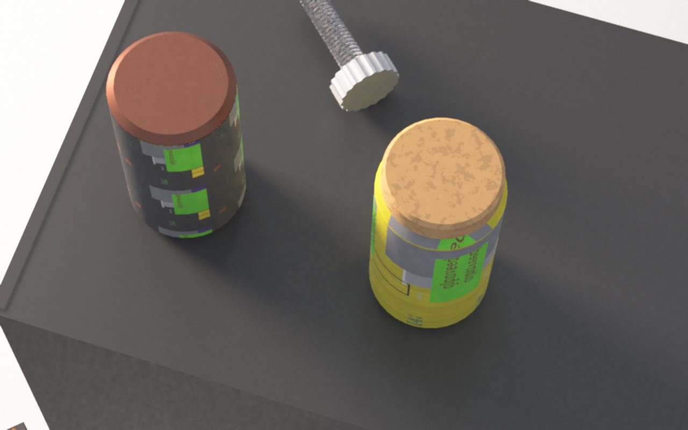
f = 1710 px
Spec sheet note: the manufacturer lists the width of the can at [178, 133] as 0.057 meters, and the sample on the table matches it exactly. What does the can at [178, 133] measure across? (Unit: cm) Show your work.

Real span = 5.7 cm (your figure)
So the width is 5.7 cm.
